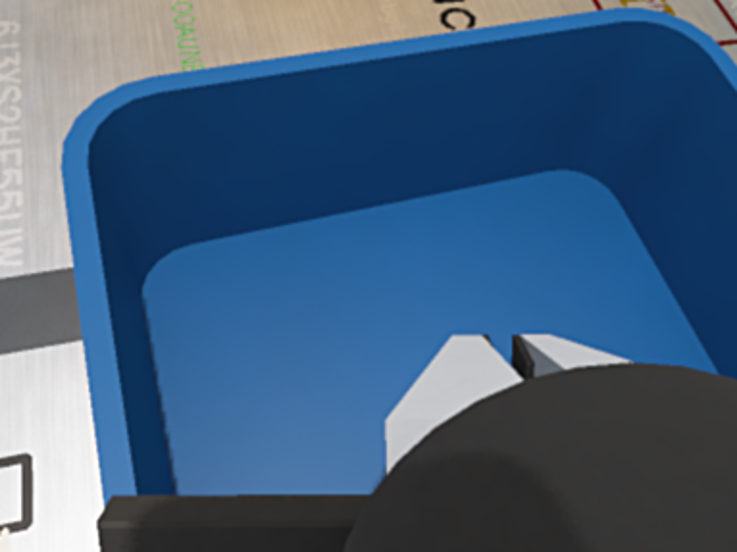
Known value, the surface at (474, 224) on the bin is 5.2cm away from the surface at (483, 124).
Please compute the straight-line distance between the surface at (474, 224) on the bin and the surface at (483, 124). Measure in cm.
5.2cm
